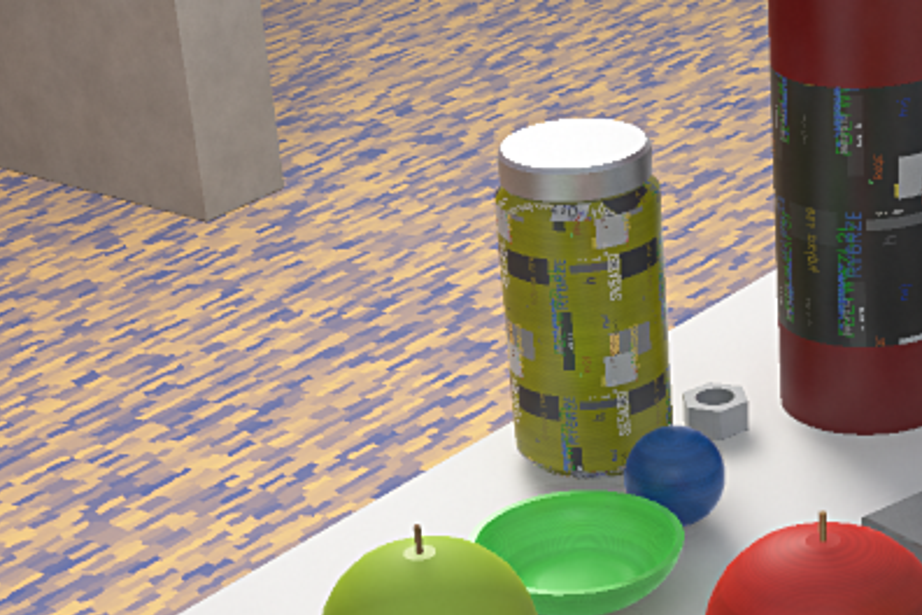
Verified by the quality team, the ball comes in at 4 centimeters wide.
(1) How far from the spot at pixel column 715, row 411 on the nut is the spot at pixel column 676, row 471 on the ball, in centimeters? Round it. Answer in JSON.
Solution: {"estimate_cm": 9}
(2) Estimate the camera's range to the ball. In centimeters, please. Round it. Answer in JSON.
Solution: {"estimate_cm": 101}
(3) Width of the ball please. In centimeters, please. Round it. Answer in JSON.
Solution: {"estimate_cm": 4}
